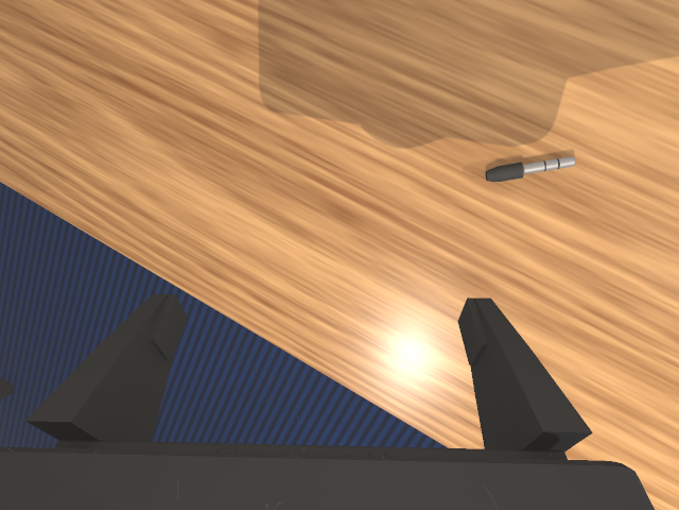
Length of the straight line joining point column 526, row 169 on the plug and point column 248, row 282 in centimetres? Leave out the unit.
23
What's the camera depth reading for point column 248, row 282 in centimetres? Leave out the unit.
30
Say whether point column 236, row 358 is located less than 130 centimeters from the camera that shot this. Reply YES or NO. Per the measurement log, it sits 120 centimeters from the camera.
YES
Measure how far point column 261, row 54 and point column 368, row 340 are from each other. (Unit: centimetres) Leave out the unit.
21
